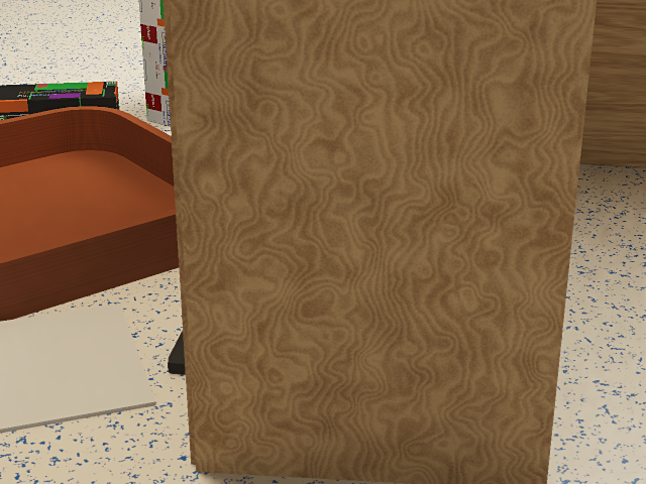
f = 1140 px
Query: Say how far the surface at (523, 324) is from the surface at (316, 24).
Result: 149 millimetres.
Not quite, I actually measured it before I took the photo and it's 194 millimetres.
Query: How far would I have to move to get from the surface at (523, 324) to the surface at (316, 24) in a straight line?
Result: 194 millimetres.
